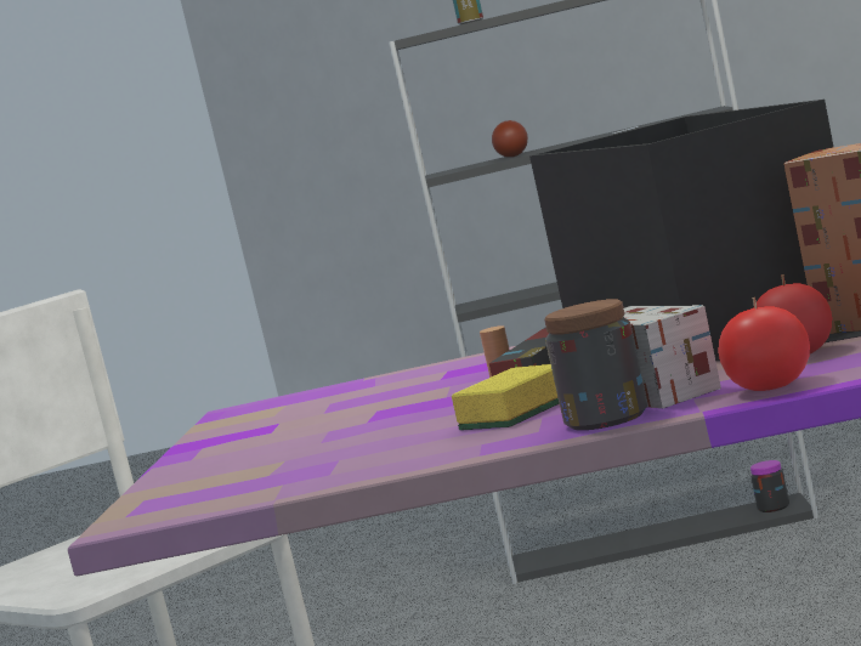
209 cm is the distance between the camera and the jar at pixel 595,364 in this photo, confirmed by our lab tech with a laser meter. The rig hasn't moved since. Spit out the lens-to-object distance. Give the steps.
Distance = 209.0 cm (your figure)
There's nothing to calculate: the depth is 209.0 cm.
